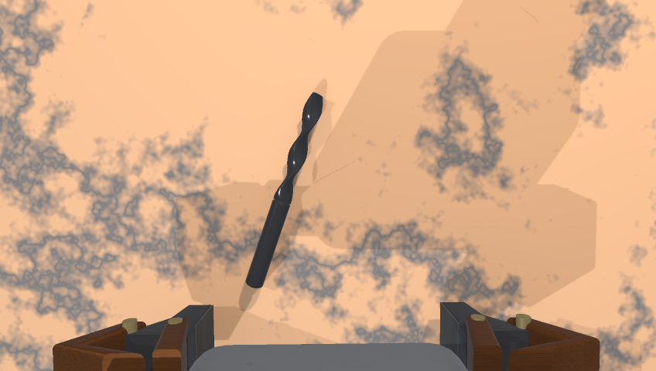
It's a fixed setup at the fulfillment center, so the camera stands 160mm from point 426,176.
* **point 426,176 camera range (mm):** 160
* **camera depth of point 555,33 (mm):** 155
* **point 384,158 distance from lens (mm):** 160
